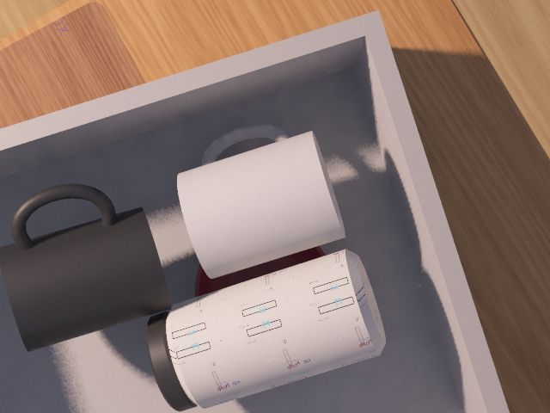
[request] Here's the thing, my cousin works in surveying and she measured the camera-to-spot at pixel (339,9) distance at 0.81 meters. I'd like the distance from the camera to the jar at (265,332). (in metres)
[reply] 0.695 meters.
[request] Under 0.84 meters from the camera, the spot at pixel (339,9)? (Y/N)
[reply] Y.
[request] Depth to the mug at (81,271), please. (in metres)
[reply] 0.694 meters.
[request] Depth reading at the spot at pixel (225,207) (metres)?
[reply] 0.704 meters.
